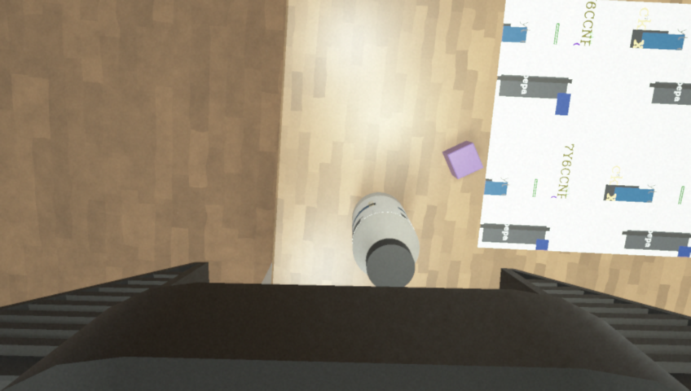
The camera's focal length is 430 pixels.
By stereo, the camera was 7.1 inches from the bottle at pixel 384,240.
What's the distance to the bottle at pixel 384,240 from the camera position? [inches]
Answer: 7.1
